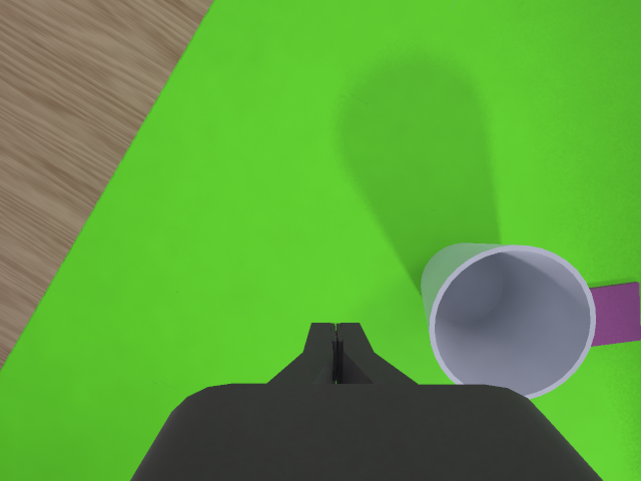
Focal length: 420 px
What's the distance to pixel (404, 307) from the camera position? 0.325 m
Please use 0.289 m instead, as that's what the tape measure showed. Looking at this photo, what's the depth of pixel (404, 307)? 0.289 m
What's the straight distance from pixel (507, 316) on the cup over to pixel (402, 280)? 0.07 m
